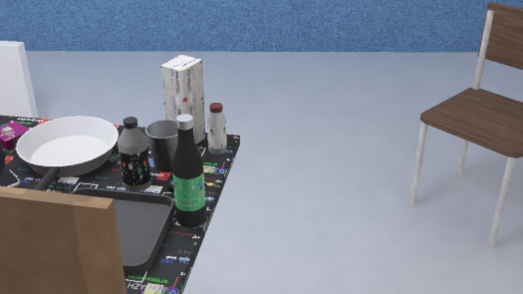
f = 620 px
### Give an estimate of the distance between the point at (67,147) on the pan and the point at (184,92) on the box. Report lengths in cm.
Straight-line distance, the point at (67,147) on the pan to the point at (184,92) on the box: 33.7cm.

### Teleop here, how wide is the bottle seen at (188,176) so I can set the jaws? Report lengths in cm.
The bottle seen at (188,176) measures 5.7cm across.

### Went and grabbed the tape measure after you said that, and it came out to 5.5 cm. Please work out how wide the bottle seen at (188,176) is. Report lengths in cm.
The width across the bottle seen at (188,176) works out to 5.5cm.

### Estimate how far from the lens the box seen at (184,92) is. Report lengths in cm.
Along the camera's viewing axis, the box seen at (184,92) is 136.8cm out.

